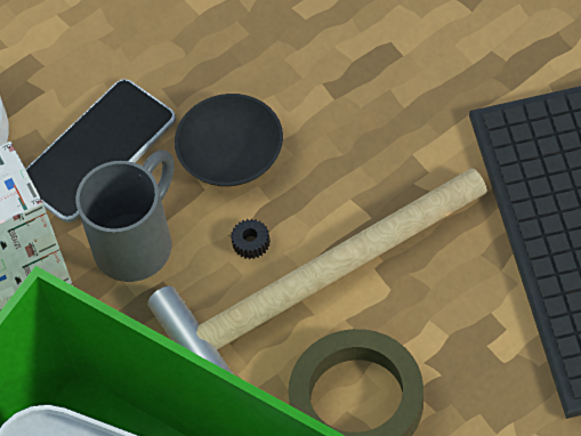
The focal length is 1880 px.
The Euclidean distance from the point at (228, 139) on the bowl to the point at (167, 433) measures 28 cm.
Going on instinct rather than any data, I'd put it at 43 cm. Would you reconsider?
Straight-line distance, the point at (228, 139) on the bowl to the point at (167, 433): 28 cm.
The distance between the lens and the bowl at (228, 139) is 167 cm.
